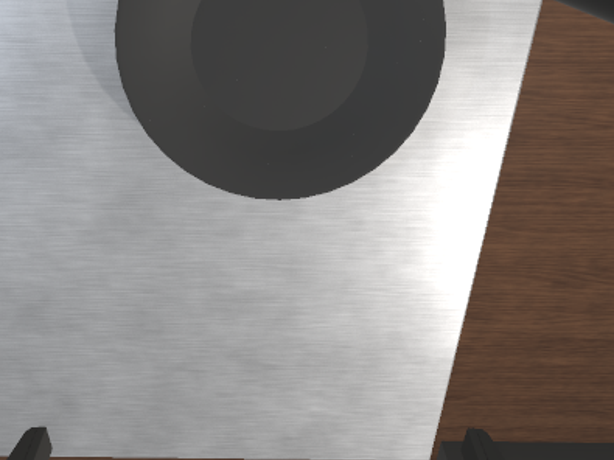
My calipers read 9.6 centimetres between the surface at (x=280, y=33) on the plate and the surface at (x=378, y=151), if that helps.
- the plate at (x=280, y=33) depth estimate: 33.2 centimetres.
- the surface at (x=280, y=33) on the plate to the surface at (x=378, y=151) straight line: 9.6 centimetres.
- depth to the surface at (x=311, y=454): 55.2 centimetres.
